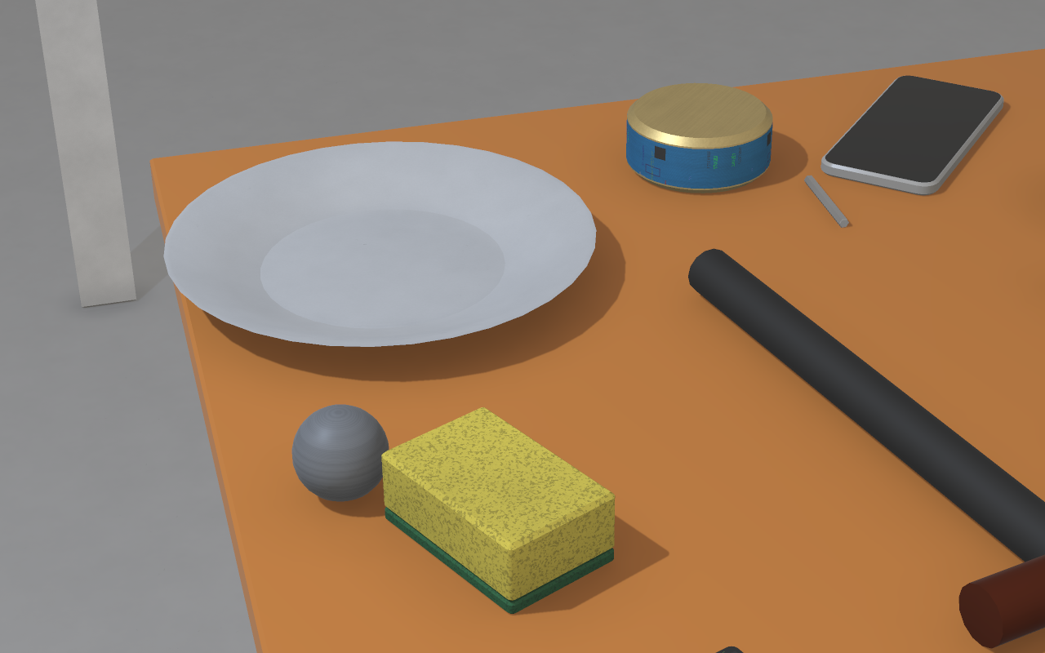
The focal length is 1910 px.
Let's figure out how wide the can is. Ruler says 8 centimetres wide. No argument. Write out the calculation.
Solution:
Physical size: about 8.0 cm (from the question)
There's nothing to calculate: the width is 8.0 cm.
